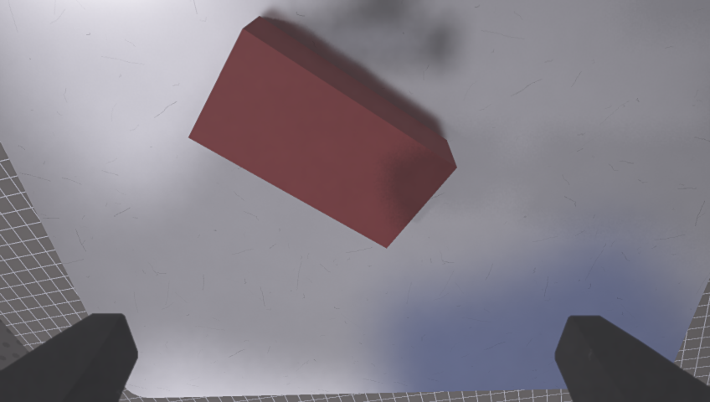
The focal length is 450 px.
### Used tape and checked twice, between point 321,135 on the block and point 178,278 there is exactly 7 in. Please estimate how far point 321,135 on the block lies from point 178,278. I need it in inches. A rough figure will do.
7 in.

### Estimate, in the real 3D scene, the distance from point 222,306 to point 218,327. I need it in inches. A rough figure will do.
1 in.

